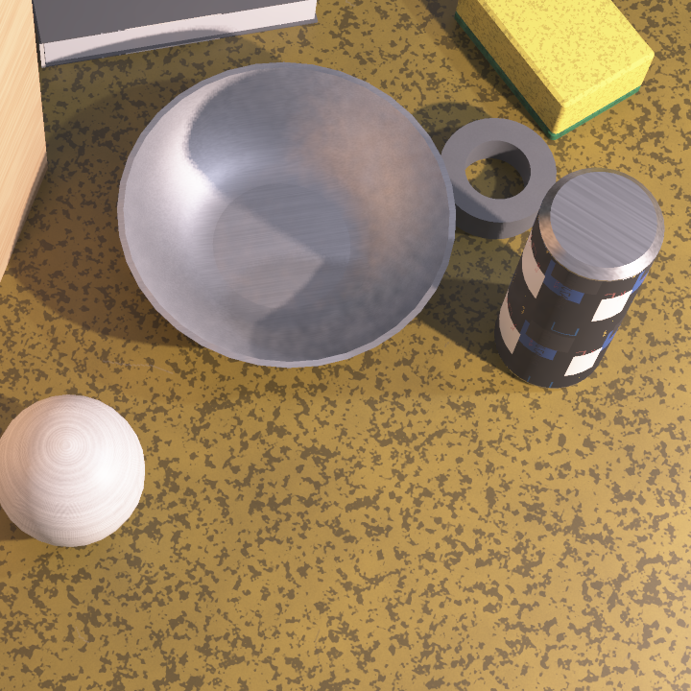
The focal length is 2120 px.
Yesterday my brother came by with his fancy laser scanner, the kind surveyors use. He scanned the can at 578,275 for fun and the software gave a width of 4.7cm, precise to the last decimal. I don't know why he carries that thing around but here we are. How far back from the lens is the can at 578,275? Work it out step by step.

True span = 4.7 cm (your figure)
Opposite edges: (523, 251), (630, 305)
Span in pixels = √((630 − 523)² + (305 − 251)²) = 120 px
Distance = focal length × true span / span in pixels = 2120 × 4.7 / 120 = 83.0 cm
